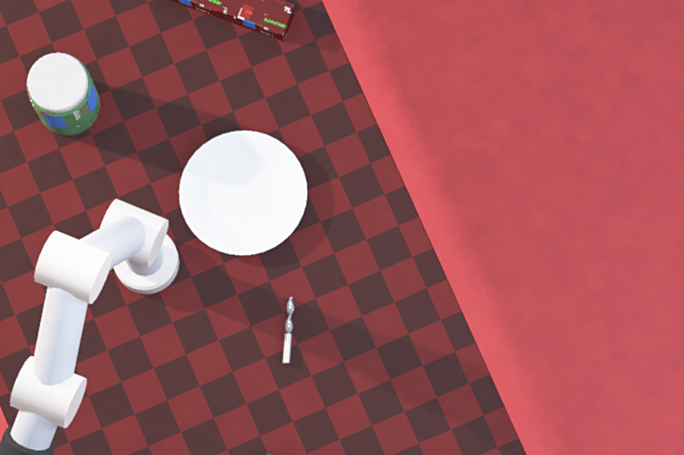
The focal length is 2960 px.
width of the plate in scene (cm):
17
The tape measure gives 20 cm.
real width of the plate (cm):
20
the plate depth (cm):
470
